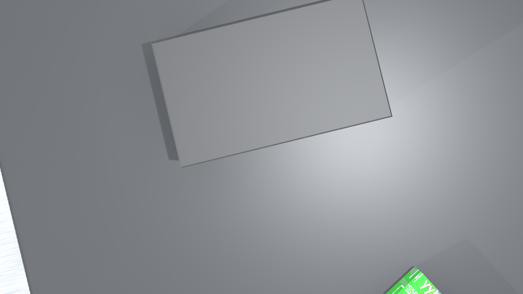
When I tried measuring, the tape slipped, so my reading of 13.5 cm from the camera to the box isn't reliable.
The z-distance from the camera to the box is 39.3 cm.
